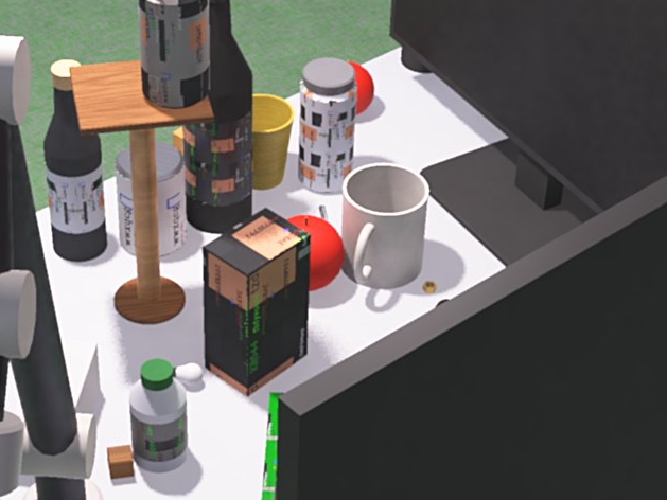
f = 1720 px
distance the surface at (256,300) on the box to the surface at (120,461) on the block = 0.2m
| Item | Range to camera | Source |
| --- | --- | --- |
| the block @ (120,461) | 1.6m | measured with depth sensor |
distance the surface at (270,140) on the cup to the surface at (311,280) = 0.2m
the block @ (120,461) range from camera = 1.6m
